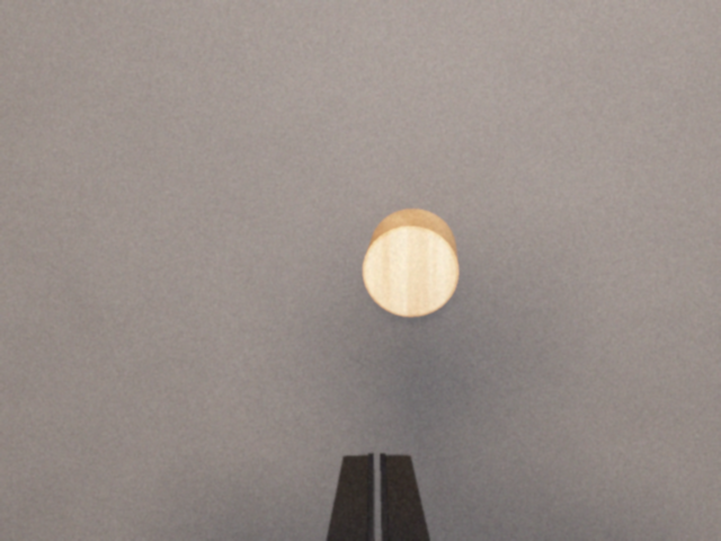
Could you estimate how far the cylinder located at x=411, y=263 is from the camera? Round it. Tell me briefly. Looks like 24 centimetres.
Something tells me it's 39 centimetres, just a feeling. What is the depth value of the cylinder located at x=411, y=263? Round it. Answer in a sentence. The camera is 24 centimetres from the cylinder located at x=411, y=263.
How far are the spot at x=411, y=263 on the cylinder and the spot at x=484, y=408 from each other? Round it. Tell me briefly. Roughly 8 centimetres in a straight line.
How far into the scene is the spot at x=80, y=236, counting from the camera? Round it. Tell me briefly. Close to 27 centimetres.
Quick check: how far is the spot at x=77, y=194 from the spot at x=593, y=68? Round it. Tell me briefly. Just about 19 centimetres.
